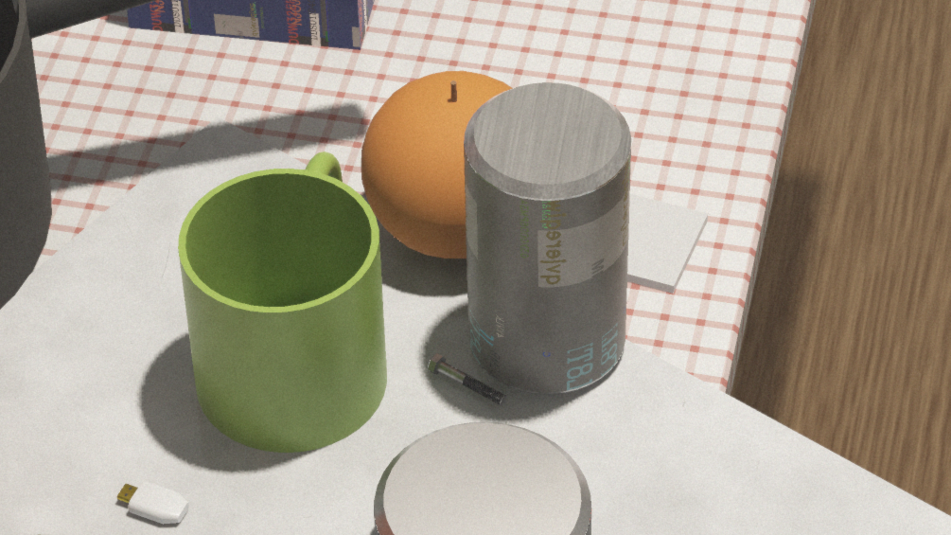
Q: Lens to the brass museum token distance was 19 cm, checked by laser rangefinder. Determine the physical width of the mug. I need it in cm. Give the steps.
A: Depth ≈ 120.8 cm
Endpoints: (186, 317), (382, 292)
Apparent size = sqrt((382 - 186)^2 + (317 - 292)^2) = 198 px
Focal length ≈ 3010 px
Real size = depth * apparent size / focal length = 120.8 * 198 / 3010 = 7.9 cm
